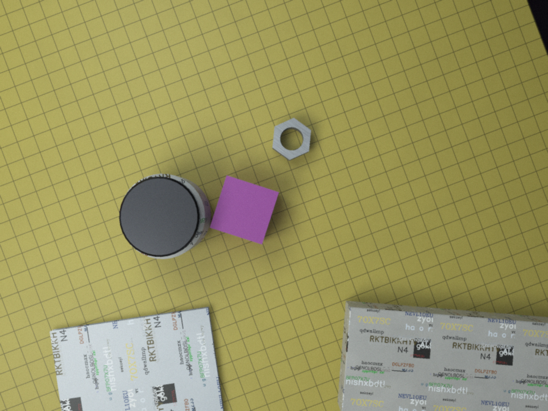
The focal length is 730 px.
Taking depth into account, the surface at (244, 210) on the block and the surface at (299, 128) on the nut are 11 cm apart.
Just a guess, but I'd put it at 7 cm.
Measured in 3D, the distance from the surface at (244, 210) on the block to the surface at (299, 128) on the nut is 11 cm.
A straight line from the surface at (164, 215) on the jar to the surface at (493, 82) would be 38 cm long.
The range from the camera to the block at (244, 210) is 73 cm.
